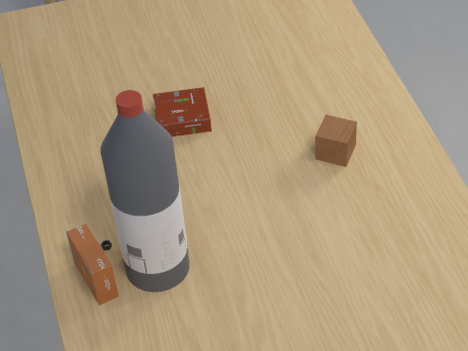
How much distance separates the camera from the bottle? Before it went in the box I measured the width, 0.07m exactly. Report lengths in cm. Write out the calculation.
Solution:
Physical span ≈ 7.0 cm (your figure)
Endpoints: (110, 198), (178, 183)
Span in the image = sqrt((178 - 110)^2 + (198 - 183)^2) = 70 px
Focal length ≈ 1030 px
Distance from the camera = focal length * physical span / span in the image = 1030 * 7.0 / 70 = 103.0 cm
